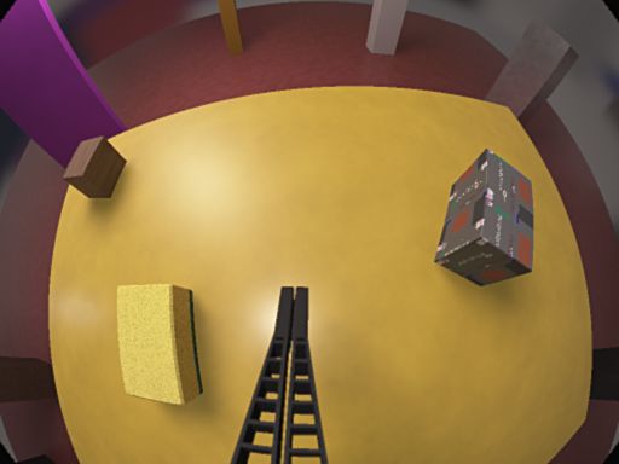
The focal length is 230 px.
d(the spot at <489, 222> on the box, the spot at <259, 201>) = 19.4 centimetres
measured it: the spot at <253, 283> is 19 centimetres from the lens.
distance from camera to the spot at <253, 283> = 19 centimetres
